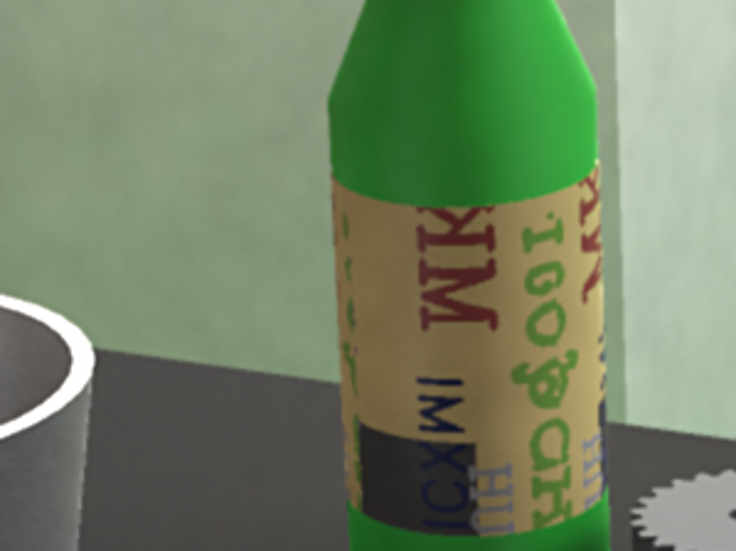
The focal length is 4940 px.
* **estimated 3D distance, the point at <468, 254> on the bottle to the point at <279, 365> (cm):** 158
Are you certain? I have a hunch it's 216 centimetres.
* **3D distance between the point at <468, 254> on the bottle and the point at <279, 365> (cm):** 158
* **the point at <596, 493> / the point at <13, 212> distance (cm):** 161
